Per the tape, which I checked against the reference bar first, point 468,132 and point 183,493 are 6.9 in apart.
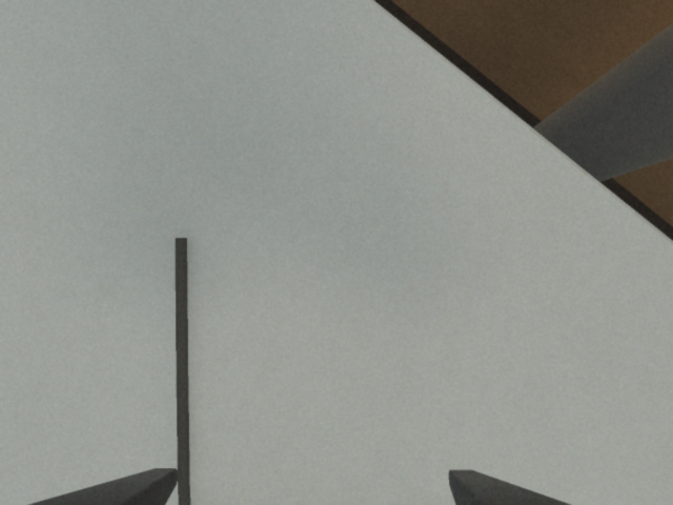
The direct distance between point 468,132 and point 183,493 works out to 6.9 in.
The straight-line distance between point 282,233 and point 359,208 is 1.2 in.
